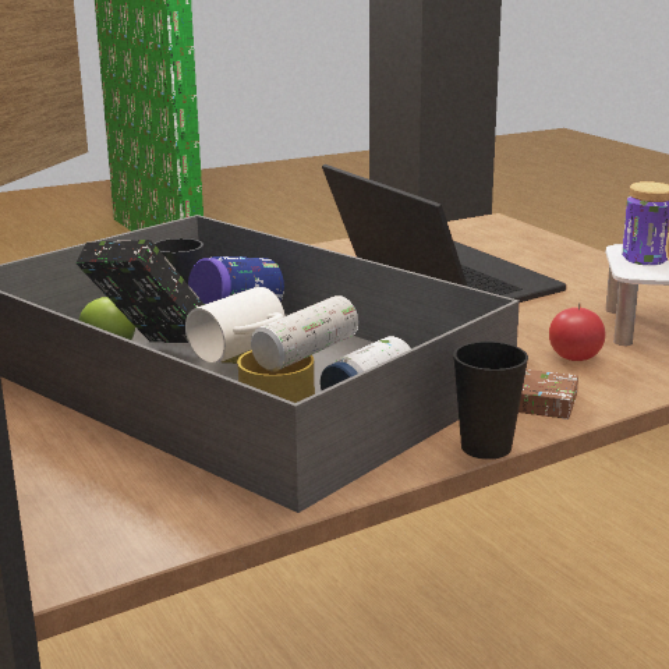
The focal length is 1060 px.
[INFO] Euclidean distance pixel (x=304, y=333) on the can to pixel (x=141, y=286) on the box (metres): 0.26
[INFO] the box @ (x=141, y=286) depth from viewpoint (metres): 1.33
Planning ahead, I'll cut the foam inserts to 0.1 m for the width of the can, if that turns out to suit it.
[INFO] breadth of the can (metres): 0.05
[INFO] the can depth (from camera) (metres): 1.2
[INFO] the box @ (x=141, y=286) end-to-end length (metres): 0.16
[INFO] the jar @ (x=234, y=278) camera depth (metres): 1.44
